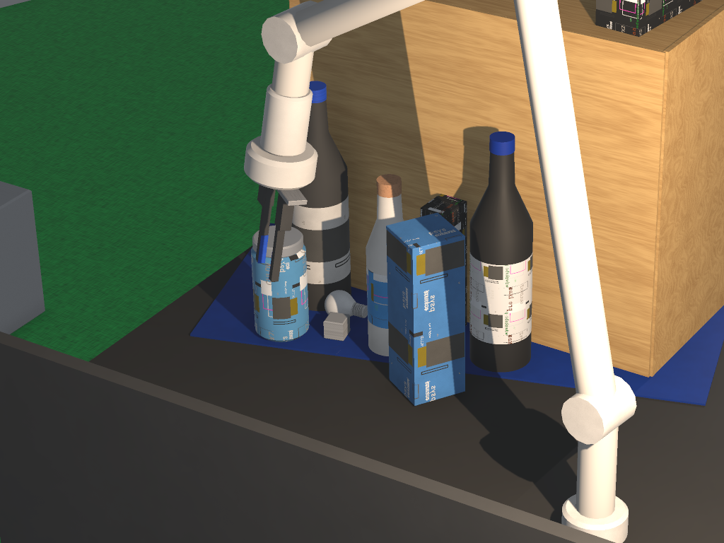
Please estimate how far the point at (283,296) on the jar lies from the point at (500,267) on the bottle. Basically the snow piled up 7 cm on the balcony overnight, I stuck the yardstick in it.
about 29 cm
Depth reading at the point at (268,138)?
about 237 cm
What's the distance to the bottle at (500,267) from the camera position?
about 250 cm
